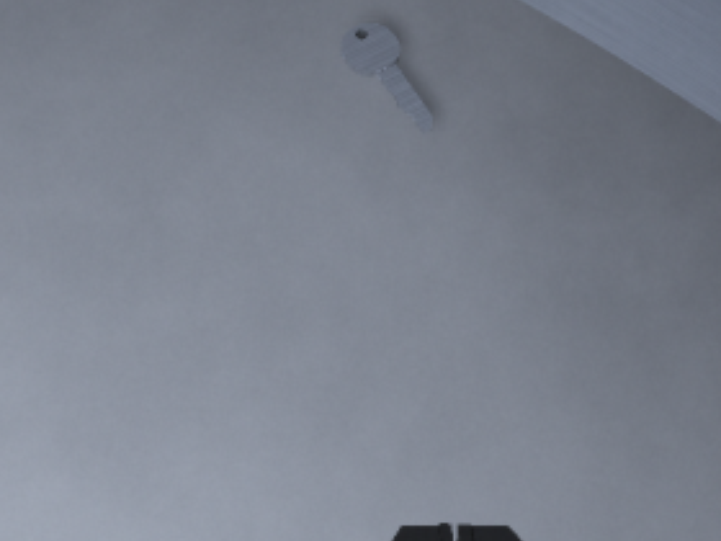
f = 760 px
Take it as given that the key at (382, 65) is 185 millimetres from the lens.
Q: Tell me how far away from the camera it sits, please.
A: 185 millimetres
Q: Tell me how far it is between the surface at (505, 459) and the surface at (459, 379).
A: ~21 millimetres
